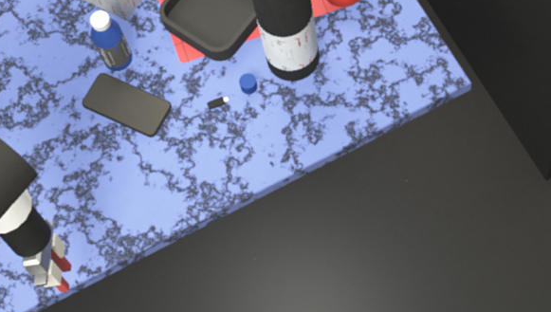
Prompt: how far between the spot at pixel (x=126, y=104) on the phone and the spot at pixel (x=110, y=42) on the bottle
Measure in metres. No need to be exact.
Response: around 0.1 metres

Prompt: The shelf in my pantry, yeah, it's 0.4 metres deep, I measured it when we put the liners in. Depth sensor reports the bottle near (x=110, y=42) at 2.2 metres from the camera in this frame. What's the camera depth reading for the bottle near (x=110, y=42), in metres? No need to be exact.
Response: 2.2 metres

